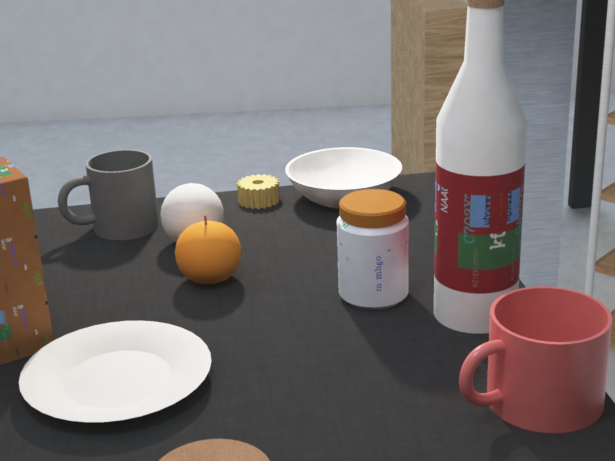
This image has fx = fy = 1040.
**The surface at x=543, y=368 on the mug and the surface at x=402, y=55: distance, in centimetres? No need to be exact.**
approx. 271 cm

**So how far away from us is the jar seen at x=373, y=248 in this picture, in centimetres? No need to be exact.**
approx. 94 cm

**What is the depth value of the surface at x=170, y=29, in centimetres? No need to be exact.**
approx. 415 cm

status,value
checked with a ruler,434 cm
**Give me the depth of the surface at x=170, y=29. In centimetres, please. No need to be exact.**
434 cm

